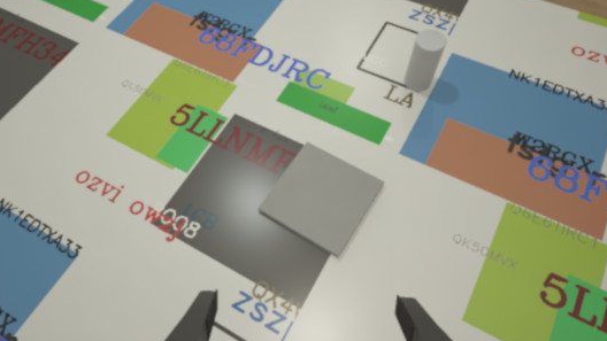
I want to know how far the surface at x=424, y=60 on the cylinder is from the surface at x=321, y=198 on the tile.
15.7cm
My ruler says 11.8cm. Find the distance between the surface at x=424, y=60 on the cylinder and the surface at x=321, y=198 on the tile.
11.8cm
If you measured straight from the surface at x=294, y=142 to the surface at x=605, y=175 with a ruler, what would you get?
20.5cm
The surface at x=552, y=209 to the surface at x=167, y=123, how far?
26.9cm
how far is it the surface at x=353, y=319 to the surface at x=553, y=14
29.8cm
